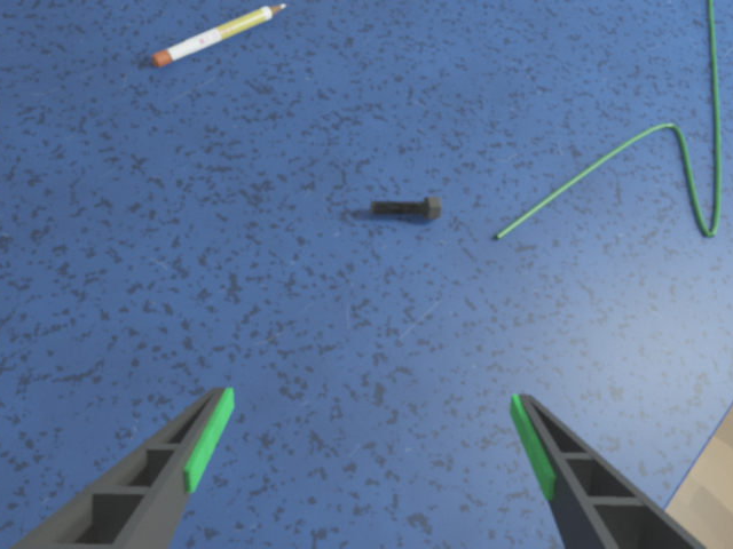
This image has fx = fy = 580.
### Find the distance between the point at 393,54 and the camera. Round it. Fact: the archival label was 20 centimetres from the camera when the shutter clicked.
40 centimetres.

